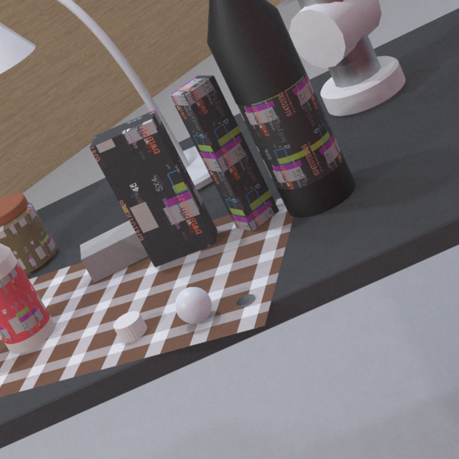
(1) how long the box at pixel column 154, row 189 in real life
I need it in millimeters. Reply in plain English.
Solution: Estimated 183 millimetres.
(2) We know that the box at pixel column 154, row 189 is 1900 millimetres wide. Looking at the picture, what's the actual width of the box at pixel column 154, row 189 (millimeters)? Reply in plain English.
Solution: 1900 millimetres can't be right. It looks like about 91 millimetres.
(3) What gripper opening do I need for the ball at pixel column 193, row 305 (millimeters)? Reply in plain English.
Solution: It's about 39 millimetres across.
